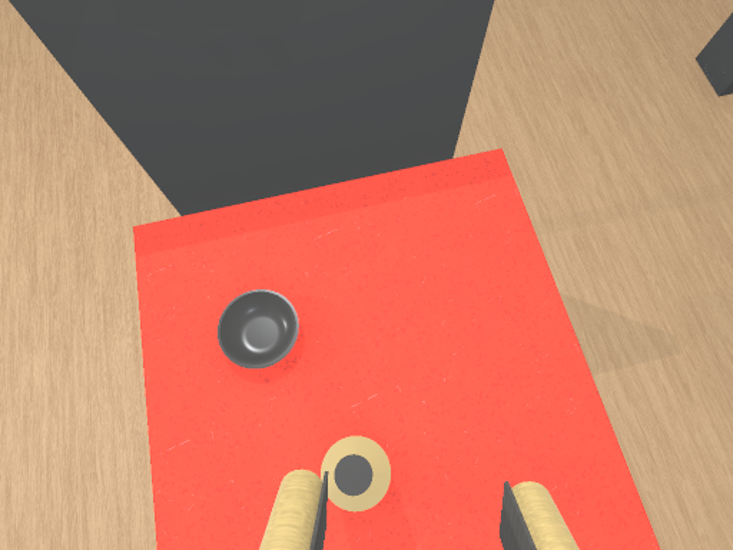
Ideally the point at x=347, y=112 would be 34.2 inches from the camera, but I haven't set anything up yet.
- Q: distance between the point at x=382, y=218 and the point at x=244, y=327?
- ~8.9 inches
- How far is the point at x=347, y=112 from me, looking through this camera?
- ~30.1 inches
